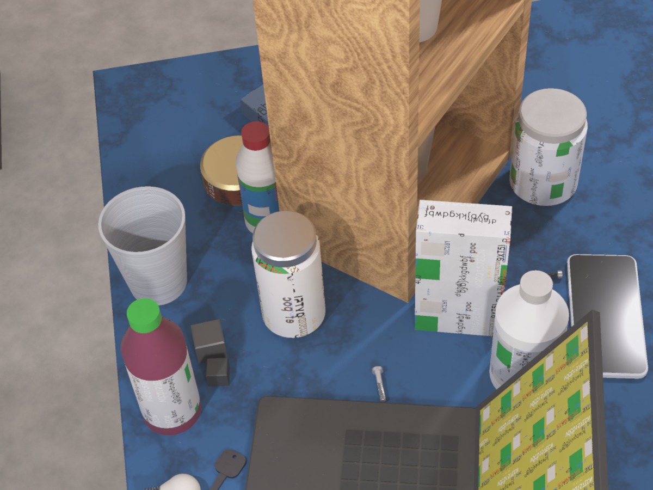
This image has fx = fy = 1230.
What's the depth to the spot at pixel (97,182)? 254.8 centimeters
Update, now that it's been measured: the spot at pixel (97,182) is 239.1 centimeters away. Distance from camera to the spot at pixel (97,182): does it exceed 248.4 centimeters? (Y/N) N
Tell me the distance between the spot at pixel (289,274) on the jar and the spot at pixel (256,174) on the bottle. 14 centimeters
